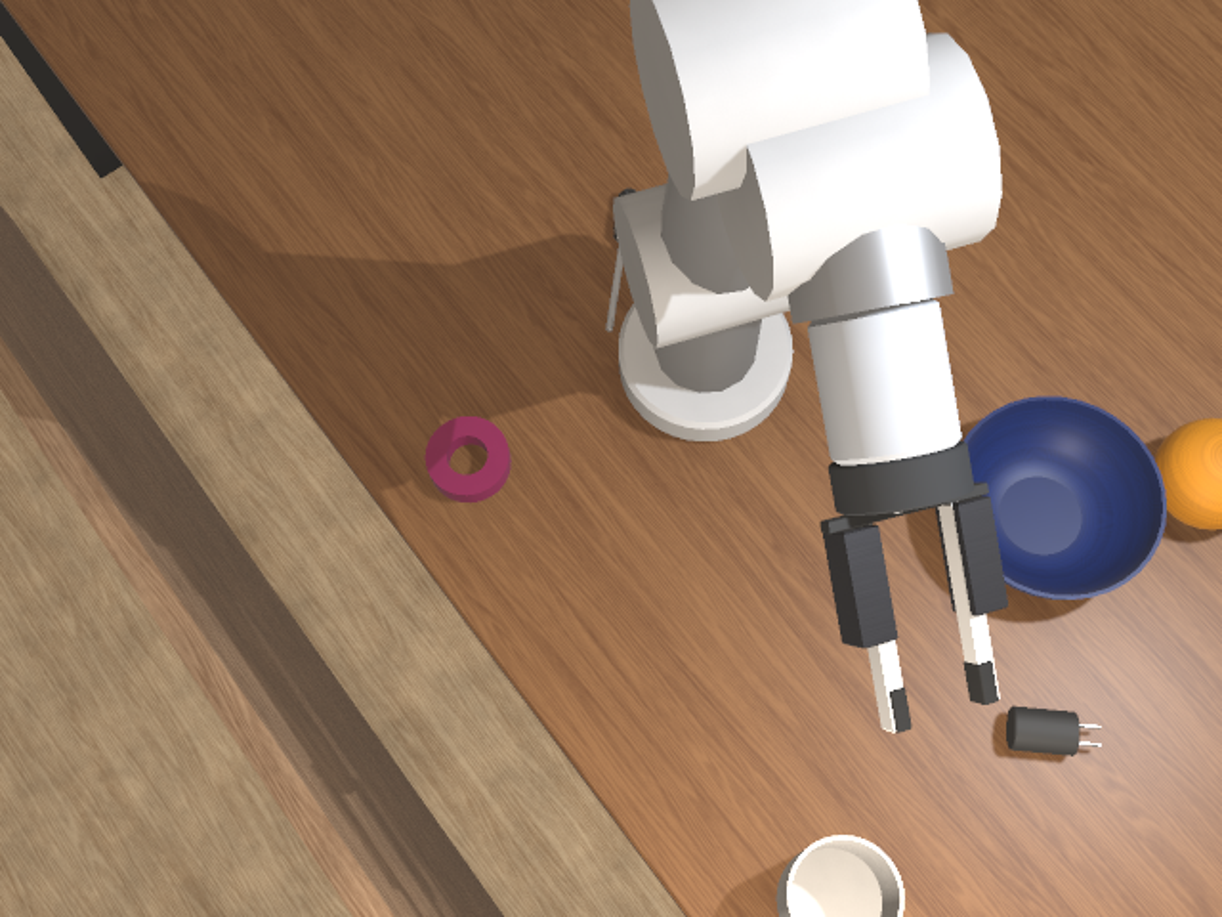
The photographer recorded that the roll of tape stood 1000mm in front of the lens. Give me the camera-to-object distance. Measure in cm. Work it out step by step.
Distance = 100.0 cm (your figure)
No estimate is needed, so the answer is 100.0 cm.
